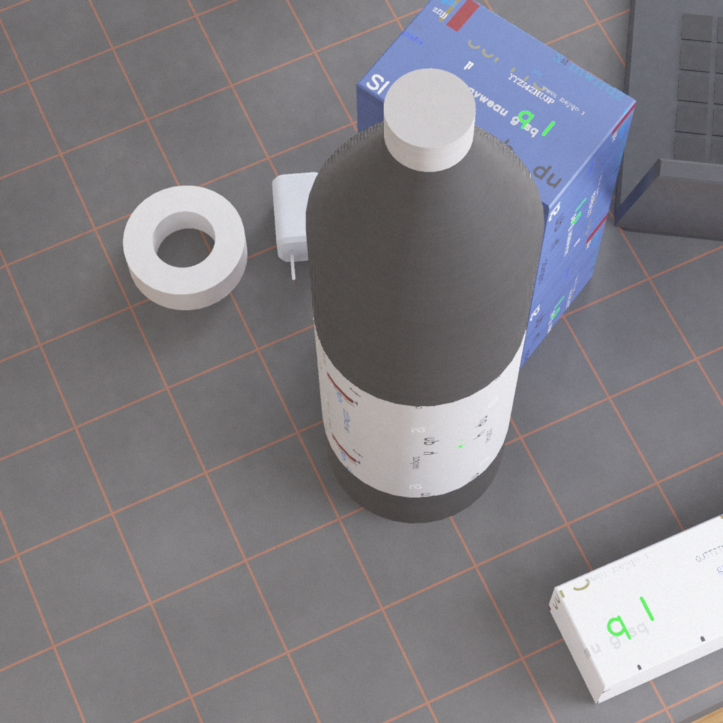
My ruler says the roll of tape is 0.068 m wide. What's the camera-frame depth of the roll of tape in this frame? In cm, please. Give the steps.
Real size ~ 6.8 cm, as given
Edges: (128, 264), (243, 231)
Size in the image = sqrt((243 - 128)**2 + (264 - 231)**2) = 120 px
Focal length ~ 1740 px
Depth = focal length * real size / size in the image = 1740 * 6.8 / 120 = 98.6 cm
